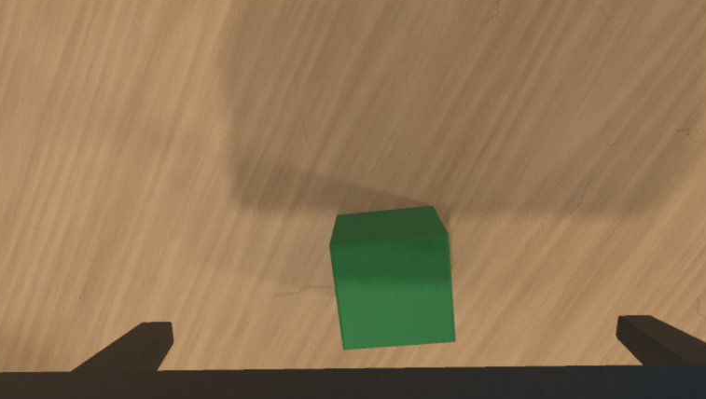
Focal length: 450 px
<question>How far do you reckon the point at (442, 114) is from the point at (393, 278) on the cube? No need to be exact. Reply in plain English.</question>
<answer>That's roughly 6 cm.</answer>
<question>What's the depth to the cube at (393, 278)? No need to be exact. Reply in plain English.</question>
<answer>Somewhere near 13 cm.</answer>
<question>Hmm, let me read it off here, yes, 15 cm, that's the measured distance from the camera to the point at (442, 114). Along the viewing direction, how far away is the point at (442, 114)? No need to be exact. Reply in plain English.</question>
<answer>That's 15 cm.</answer>
